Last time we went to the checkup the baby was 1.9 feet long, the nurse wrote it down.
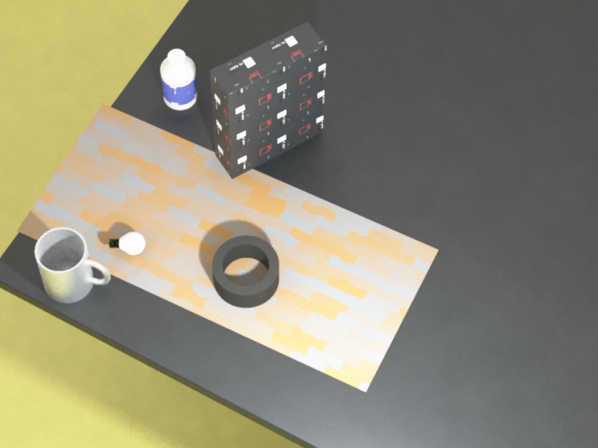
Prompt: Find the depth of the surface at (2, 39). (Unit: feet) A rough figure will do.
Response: I'd estimate 12 feet.

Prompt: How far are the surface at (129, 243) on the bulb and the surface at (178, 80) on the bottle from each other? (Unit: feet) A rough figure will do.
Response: They're about 1 foot apart.

